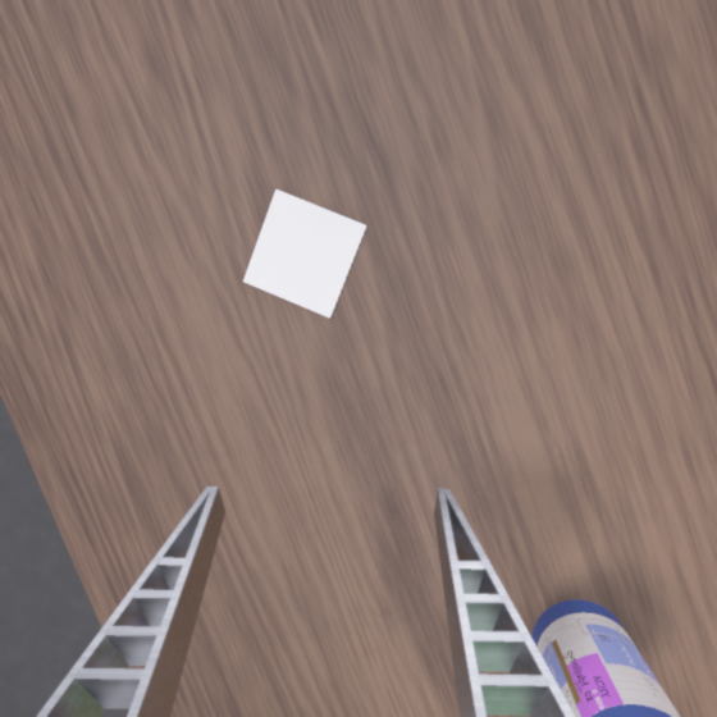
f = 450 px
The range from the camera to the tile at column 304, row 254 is 0.34 metres.
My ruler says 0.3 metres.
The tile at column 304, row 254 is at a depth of 0.3 metres.
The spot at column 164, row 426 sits 0.33 metres from the camera.
